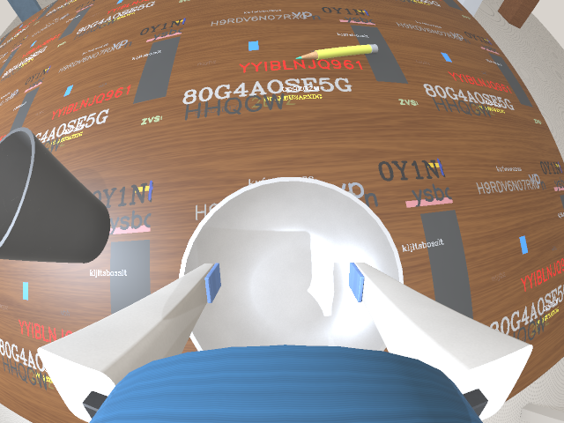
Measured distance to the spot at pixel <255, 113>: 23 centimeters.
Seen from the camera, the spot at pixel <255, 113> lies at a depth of 23 centimeters.
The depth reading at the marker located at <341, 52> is 24.9 centimeters.
